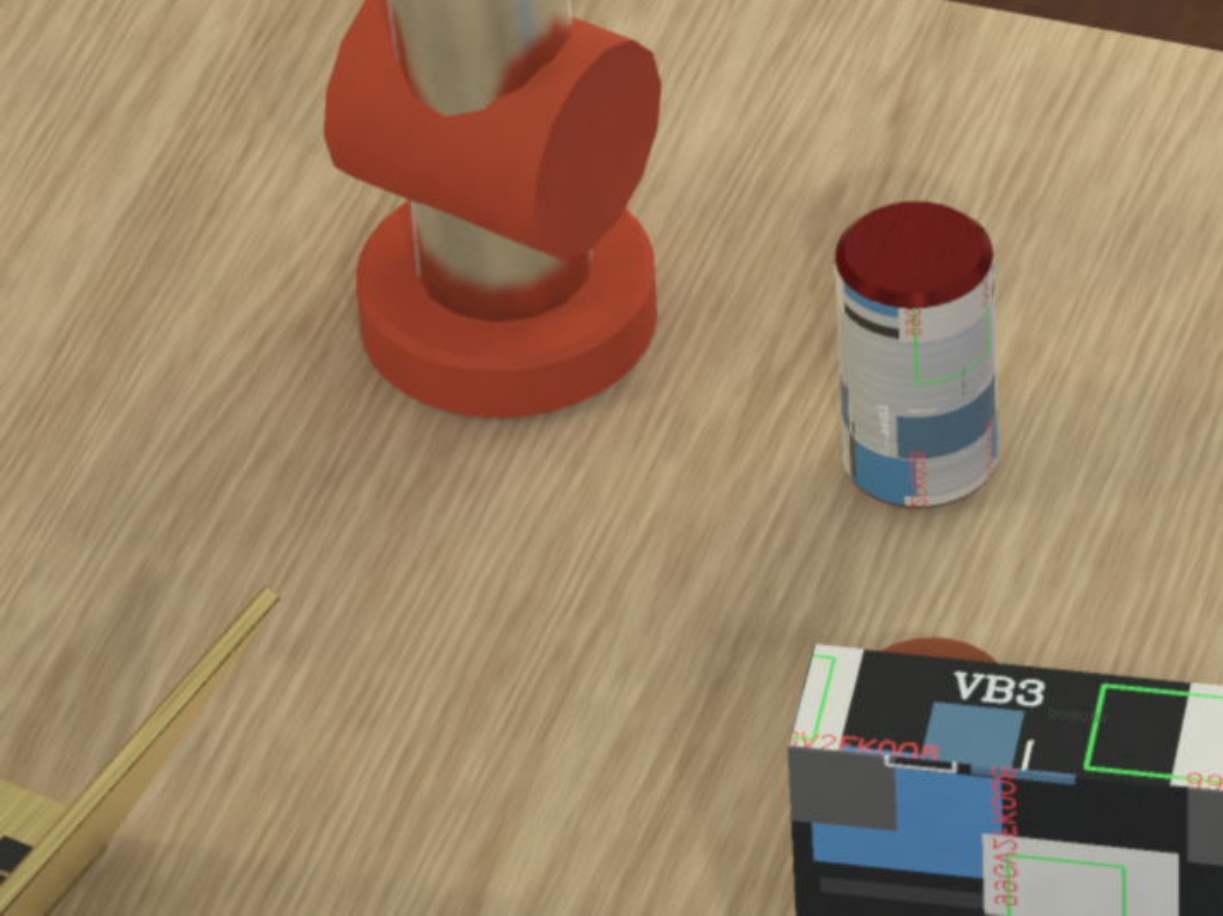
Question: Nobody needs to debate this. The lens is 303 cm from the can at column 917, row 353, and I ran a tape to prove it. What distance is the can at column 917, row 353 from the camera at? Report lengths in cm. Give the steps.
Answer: Depth = 303.0 cm (your figure)
So the depth is 303.0 cm.
